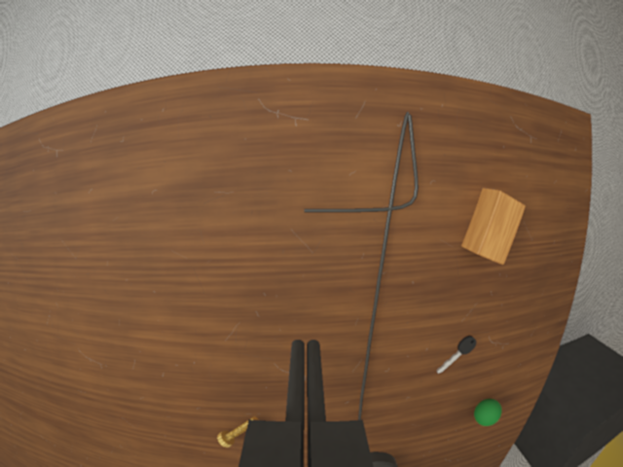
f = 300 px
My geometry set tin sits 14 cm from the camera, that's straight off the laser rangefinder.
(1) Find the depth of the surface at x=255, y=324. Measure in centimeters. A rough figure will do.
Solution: 24
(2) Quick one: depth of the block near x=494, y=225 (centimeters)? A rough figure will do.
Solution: 21
